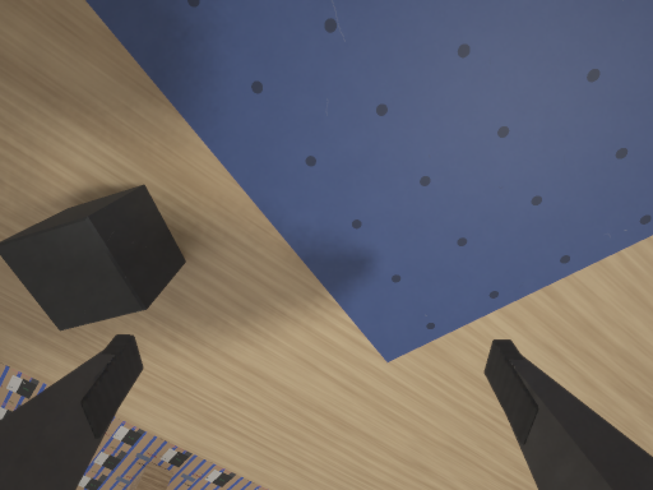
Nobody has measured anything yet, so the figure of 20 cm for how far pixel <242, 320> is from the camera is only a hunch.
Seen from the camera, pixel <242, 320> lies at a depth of 17.2 cm.
